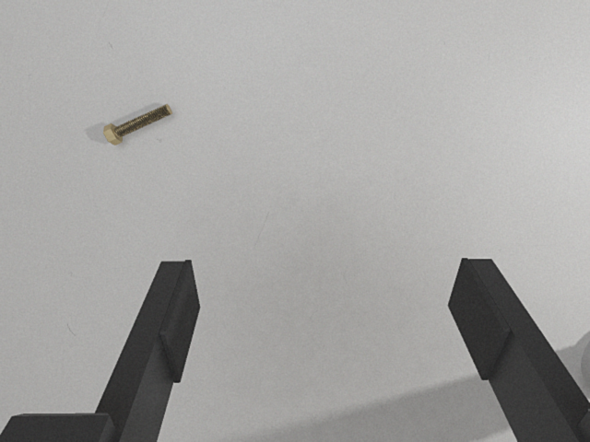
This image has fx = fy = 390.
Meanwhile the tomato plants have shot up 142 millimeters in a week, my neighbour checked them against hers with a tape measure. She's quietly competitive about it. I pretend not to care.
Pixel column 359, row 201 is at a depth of 302 millimeters.
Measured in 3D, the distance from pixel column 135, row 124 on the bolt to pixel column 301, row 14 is 136 millimeters.
